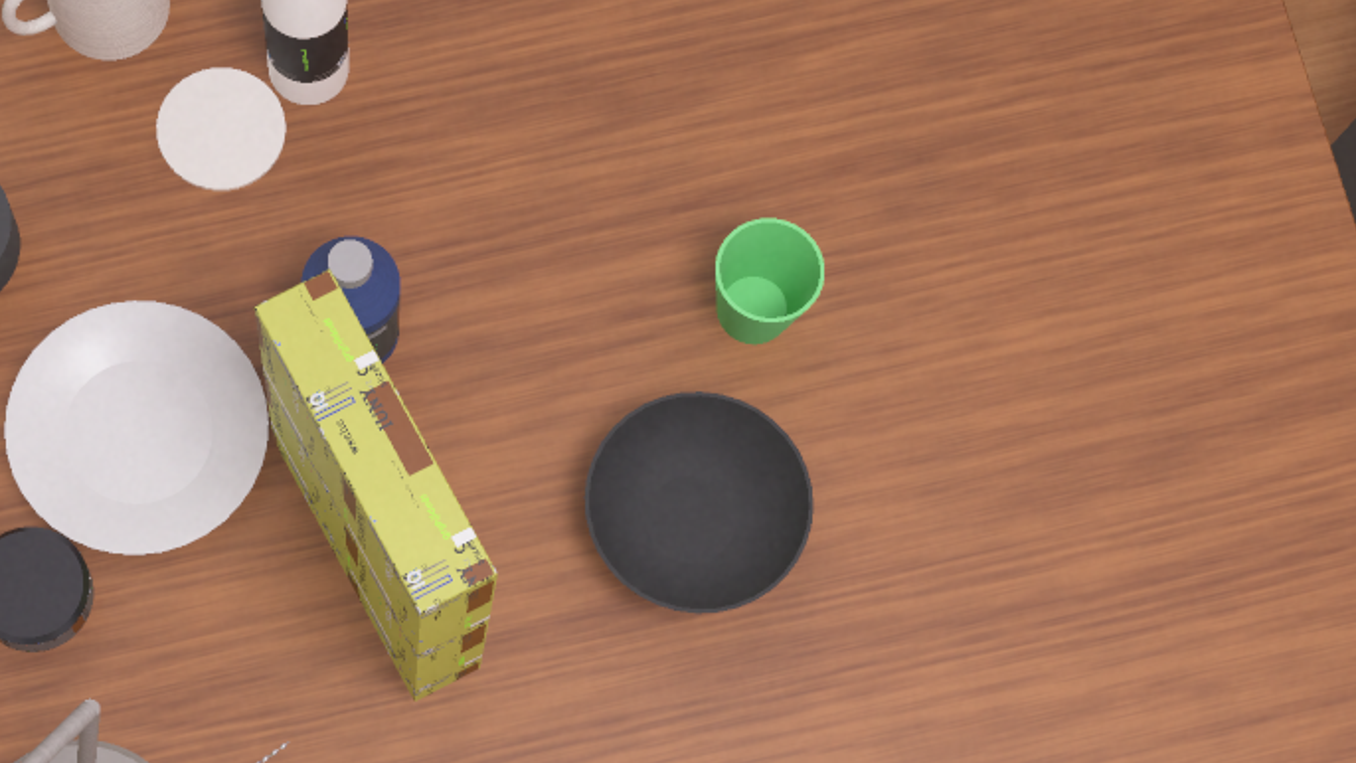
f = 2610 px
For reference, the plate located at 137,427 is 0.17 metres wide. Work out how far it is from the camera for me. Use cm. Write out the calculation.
True span = 17.0 cm, as given
Edge pixels: (45, 519), (228, 336)
Apparent span = √((228 - 45)² + (519 - 336)²) = 259 px
Depth = focal length × true span / apparent span = 2610 × 17.0 / 259 = 171.3 cm
